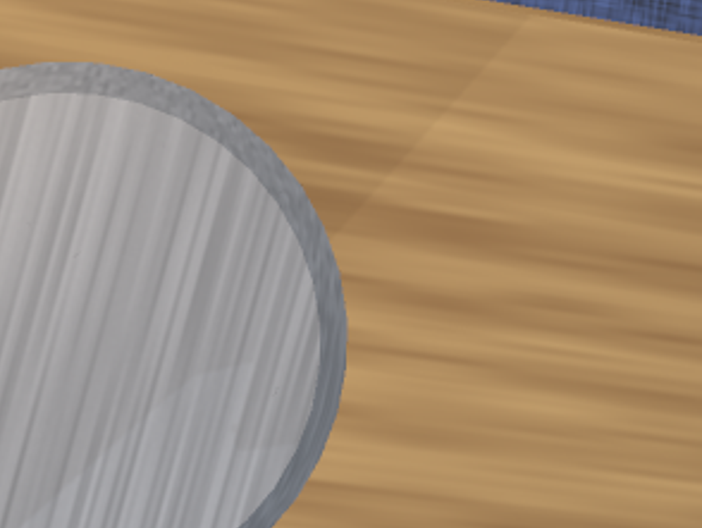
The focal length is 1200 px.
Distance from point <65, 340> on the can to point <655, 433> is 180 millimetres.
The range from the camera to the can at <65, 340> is 134 millimetres.
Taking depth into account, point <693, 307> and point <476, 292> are 51 millimetres apart.
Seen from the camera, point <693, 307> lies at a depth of 280 millimetres.
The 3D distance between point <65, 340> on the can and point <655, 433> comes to 180 millimetres.
